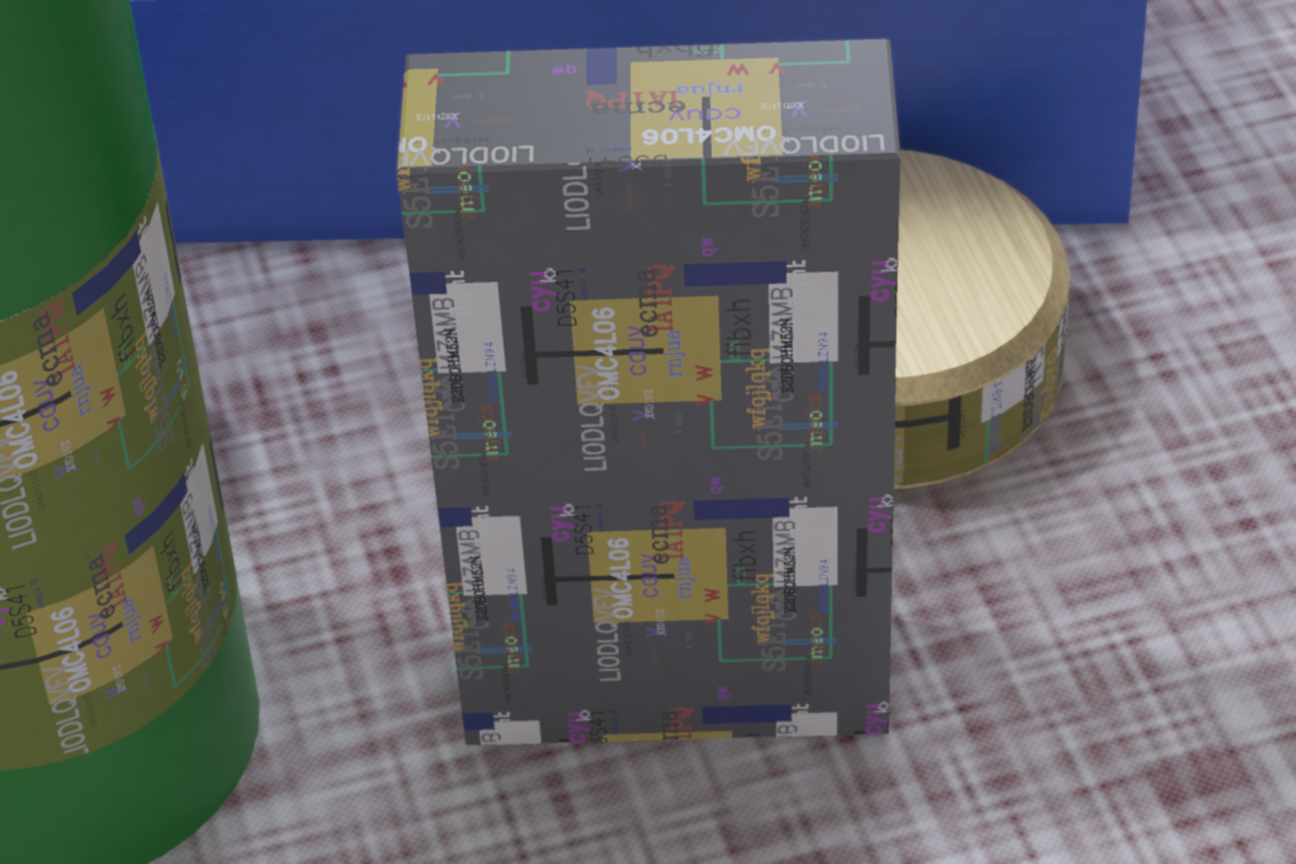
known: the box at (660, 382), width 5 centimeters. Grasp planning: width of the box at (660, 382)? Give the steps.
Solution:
Actual size = 5.0 cm (from the question)
Answer: 5.0 cm
